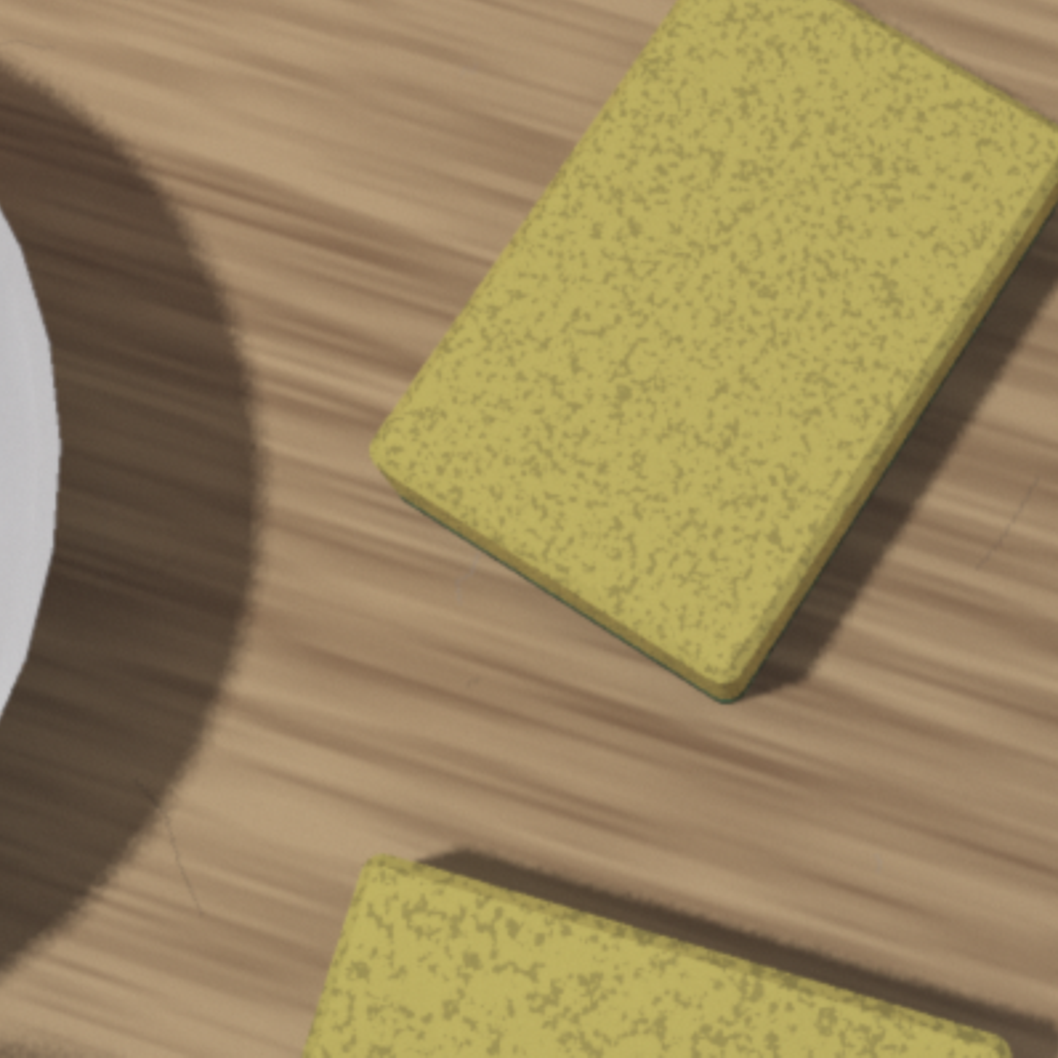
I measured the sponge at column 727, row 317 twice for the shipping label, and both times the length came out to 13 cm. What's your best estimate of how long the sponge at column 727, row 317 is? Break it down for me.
Real size = 13.0 cm (from the question)
Answer: 13.0 cm
